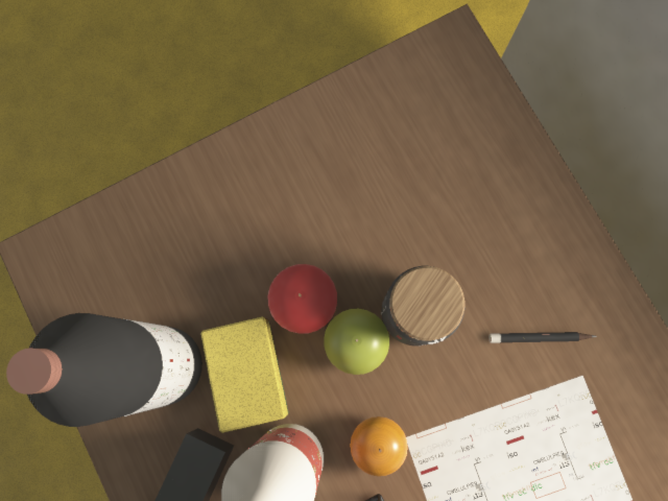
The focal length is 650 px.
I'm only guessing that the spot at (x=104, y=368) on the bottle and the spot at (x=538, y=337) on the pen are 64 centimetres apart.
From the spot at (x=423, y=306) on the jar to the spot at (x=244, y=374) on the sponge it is 21 centimetres.
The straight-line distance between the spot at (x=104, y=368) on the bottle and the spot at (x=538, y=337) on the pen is 46 centimetres.
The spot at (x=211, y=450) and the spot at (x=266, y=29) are 107 centimetres apart.
